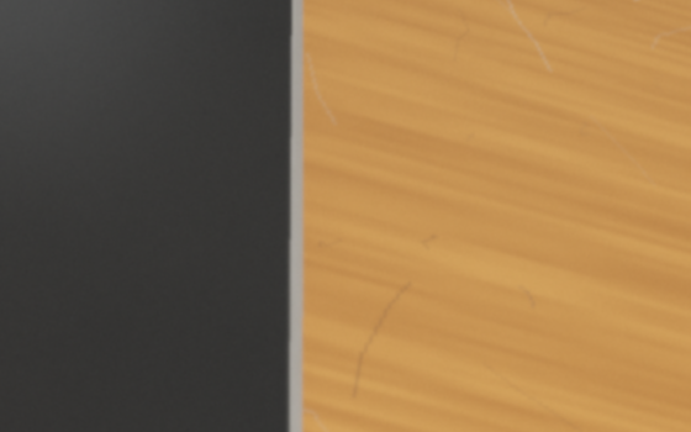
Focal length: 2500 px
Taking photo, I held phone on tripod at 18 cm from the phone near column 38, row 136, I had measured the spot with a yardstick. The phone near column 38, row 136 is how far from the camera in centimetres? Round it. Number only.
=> 18
